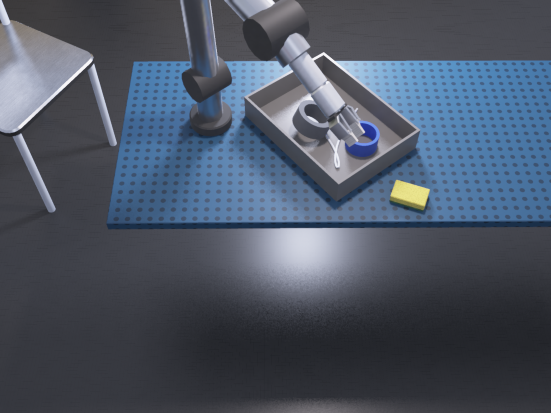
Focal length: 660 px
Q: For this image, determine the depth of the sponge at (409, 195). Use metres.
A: approx. 1.7 metres
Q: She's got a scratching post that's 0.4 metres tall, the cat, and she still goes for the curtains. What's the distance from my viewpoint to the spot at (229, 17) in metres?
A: approx. 3.2 metres
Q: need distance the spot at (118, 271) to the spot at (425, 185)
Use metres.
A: approx. 1.2 metres
